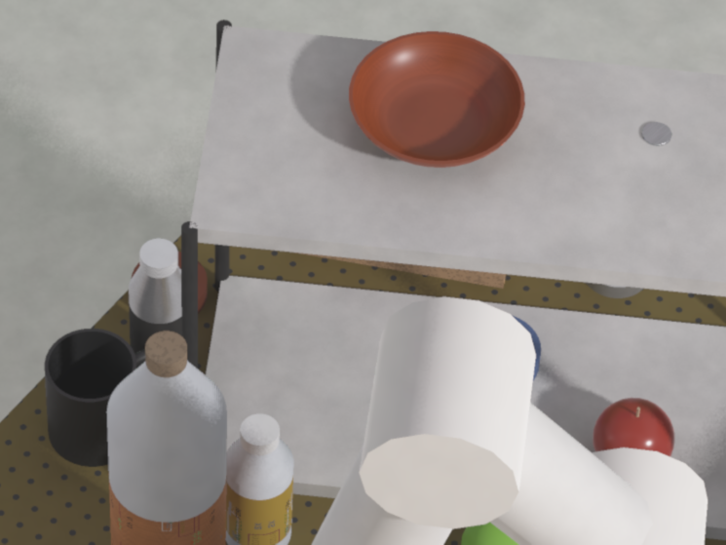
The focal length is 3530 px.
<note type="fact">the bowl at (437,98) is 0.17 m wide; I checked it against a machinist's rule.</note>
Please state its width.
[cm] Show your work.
Actual size = 17.0 cm, as given
There's nothing to calculate: the width is 17.0 cm.
